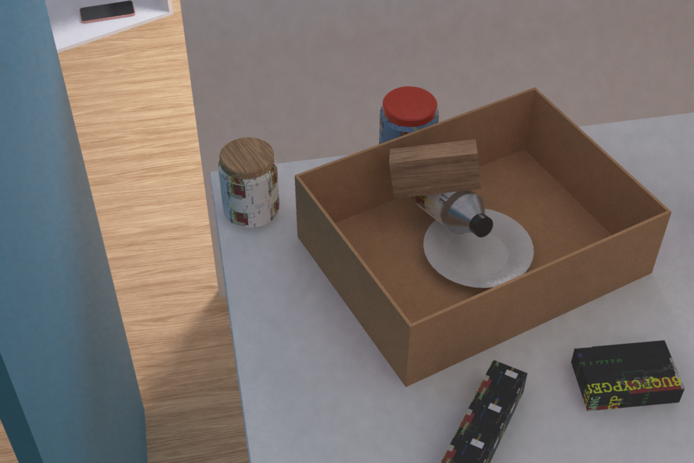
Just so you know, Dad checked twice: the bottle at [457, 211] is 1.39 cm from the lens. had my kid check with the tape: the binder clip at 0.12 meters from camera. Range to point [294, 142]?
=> 1.92 meters.
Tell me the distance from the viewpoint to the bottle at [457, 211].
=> About 1.39 meters, going by the photo. Is 1.39 cm a typo?
